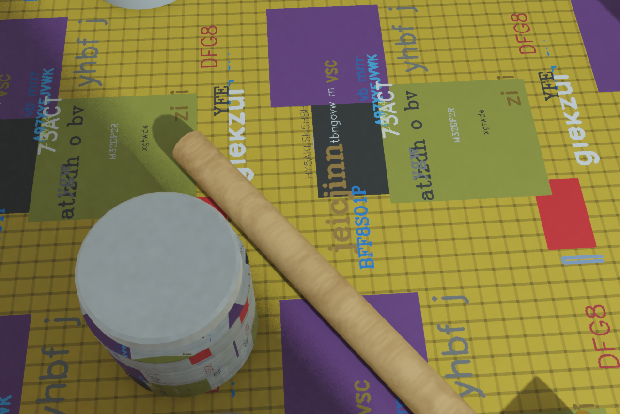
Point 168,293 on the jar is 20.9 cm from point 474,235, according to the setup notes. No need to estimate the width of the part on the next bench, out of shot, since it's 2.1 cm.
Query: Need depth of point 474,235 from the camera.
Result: about 45.1 cm
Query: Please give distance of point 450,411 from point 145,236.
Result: about 18.1 cm
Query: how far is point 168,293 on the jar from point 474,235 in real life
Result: 20.9 cm
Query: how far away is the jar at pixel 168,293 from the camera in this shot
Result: about 32.9 cm
